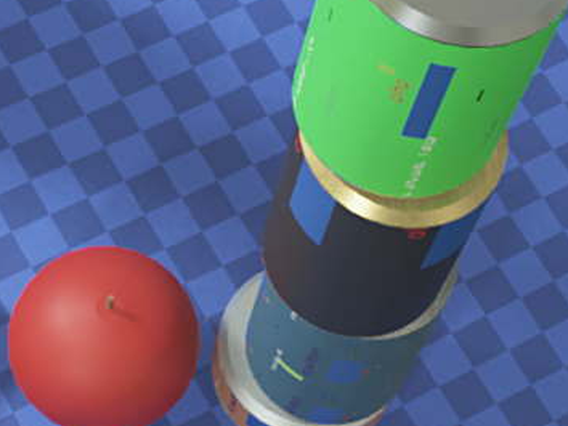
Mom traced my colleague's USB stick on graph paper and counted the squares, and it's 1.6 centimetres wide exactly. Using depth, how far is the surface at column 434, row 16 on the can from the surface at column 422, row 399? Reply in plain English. The segment joining the surface at column 434, row 16 on the can and the surface at column 422, row 399 has a length of 37.3 centimetres.
